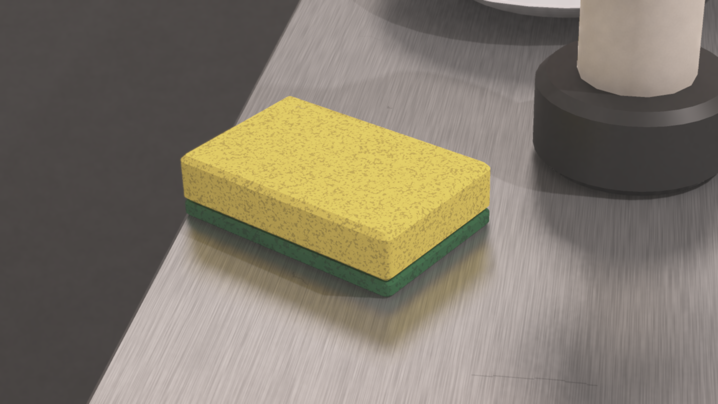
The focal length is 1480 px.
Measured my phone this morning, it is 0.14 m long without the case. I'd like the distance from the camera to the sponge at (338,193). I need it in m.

The sponge at (338,193) sits about 0.511 m away.

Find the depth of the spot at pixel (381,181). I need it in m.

I'd say 0.518 m.

